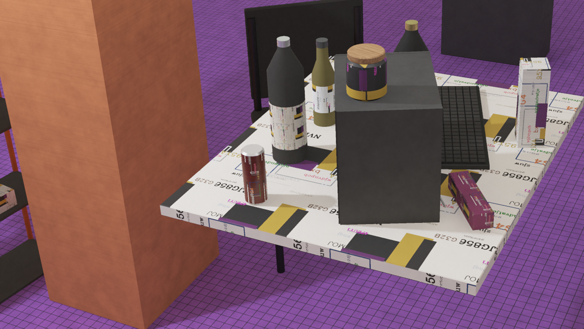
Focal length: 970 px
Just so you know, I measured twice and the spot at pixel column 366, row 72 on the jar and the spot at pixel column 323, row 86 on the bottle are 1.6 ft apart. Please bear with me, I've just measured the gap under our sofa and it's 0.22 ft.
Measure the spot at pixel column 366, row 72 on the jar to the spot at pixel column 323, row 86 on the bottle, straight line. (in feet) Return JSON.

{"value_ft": 1.6}

